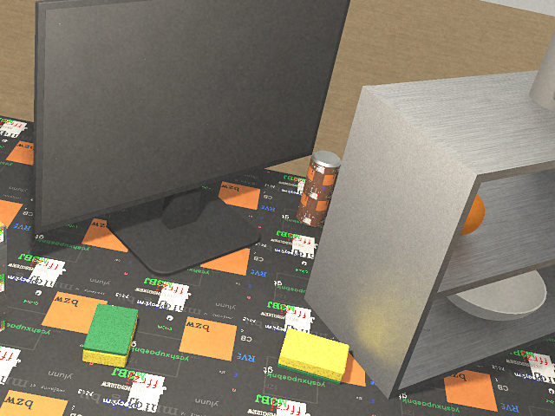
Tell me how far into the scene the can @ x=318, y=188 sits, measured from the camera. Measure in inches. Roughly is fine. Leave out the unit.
52
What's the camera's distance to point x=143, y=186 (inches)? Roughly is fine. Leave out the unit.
45
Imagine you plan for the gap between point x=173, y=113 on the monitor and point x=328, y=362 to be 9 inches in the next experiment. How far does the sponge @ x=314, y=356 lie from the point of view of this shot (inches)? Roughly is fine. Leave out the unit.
42
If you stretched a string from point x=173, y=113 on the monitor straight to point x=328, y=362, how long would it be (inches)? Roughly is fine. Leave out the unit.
17
